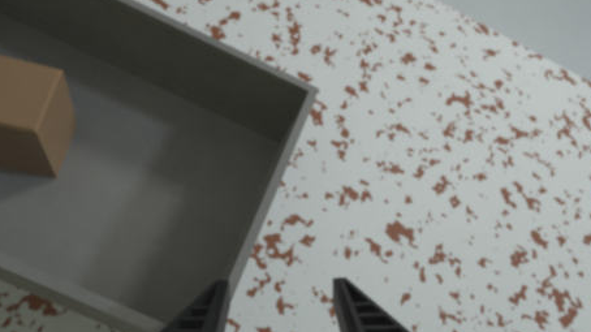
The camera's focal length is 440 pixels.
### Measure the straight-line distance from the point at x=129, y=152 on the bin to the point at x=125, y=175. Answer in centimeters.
1.4 cm

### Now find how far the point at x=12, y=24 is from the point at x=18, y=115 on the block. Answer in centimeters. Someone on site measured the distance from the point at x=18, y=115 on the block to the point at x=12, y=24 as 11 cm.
11 cm

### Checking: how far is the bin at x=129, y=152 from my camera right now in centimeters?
24.9 cm

